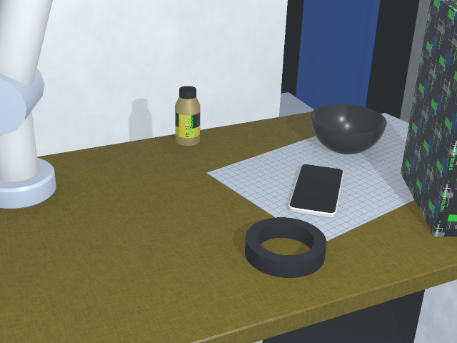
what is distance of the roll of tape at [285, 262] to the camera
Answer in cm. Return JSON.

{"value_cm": 84.1}

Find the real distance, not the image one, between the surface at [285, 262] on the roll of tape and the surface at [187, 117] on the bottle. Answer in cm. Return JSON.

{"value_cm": 40.7}

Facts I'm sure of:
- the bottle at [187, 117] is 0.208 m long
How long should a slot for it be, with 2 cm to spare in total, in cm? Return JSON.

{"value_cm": 22.8}

